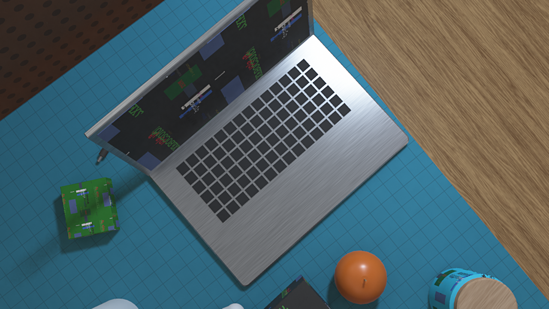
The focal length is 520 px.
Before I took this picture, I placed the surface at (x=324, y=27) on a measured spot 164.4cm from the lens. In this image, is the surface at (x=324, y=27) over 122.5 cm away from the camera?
Yes.

